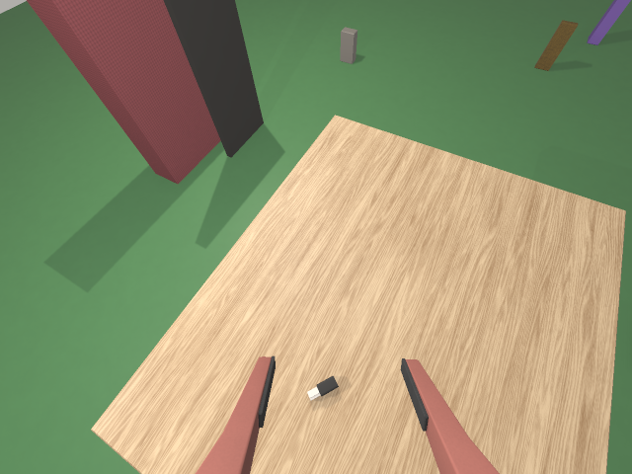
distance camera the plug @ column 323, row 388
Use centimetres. 40.6
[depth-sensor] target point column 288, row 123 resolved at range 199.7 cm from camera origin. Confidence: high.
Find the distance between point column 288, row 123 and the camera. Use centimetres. 199.7
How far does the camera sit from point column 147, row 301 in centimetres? 141.3
